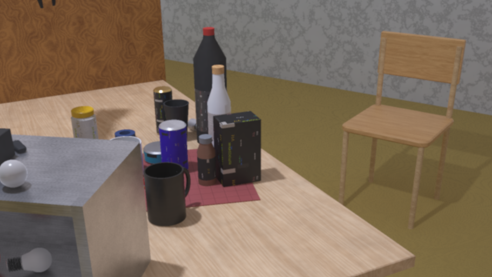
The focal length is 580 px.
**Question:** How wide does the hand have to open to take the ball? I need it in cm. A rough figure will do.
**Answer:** Something like 4 cm.

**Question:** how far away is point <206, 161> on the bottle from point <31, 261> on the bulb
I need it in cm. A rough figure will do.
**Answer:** Estimated: 48 cm.

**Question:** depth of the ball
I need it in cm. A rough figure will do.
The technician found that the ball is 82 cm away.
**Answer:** The camera is 82 cm from the ball.

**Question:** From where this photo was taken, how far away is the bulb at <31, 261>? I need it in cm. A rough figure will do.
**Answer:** 102 cm from the camera.

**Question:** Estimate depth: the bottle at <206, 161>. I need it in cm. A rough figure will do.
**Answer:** It's 135 cm away.

